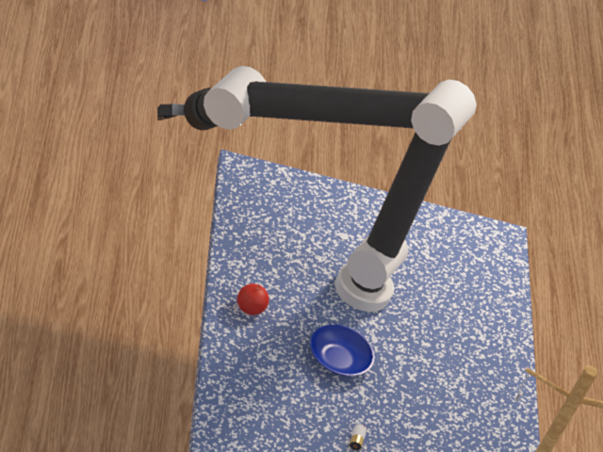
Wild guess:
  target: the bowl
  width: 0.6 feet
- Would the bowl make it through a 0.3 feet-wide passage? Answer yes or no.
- No.
